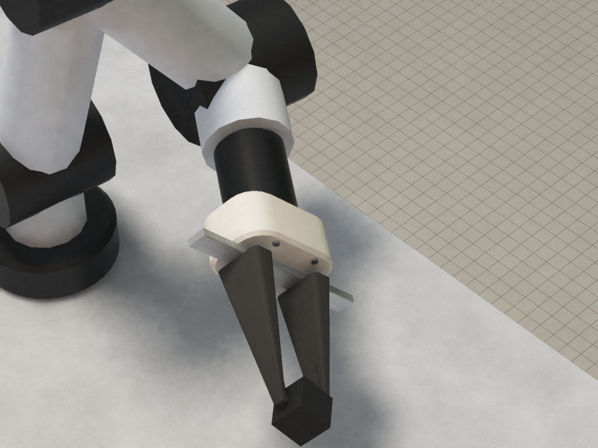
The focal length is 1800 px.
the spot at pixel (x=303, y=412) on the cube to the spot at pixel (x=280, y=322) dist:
264mm
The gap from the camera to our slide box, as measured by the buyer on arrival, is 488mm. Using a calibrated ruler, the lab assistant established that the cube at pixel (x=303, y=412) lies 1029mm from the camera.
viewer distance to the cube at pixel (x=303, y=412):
1029mm
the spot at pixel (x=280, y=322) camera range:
1290mm
